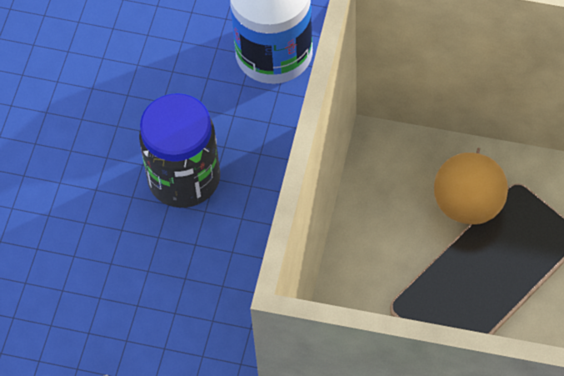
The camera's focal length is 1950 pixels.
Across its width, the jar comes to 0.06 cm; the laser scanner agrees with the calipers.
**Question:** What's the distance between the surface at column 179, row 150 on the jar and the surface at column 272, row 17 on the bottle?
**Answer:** 0.14 m

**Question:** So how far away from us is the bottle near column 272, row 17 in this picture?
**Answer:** 1.6 m

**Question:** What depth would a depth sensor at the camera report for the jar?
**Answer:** 1.53 m

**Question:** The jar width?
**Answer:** I think there's been a mix-up: it looks like 0.06 m, not 0.06 cm.

